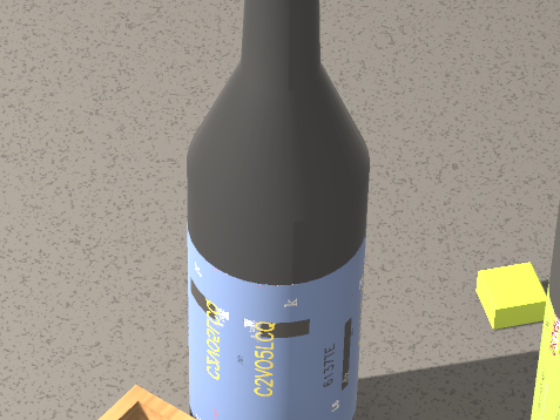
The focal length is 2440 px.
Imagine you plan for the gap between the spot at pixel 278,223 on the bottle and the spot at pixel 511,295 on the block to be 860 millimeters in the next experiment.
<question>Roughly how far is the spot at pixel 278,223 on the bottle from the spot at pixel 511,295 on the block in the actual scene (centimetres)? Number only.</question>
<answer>24.3</answer>
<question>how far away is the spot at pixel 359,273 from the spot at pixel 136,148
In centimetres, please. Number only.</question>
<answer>28.3</answer>
